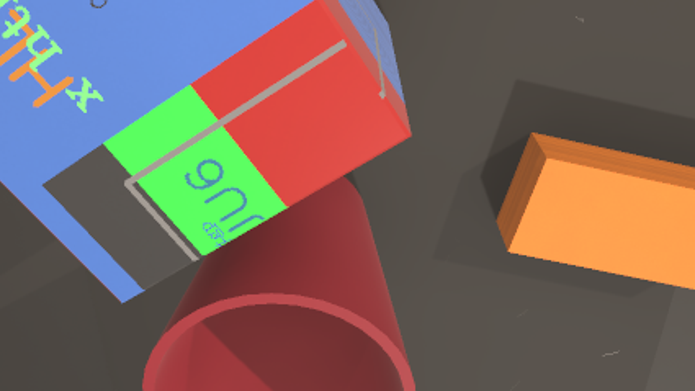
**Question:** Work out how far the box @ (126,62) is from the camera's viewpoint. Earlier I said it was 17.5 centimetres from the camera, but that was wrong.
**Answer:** 13 centimetres

